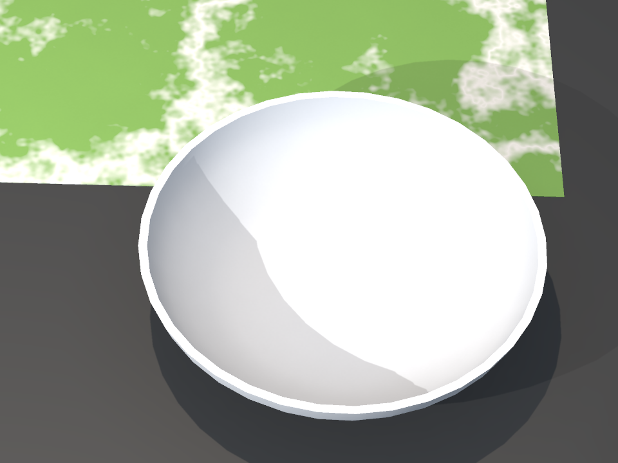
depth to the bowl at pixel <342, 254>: 0.692 metres
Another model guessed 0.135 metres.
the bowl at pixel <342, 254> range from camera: 0.692 metres
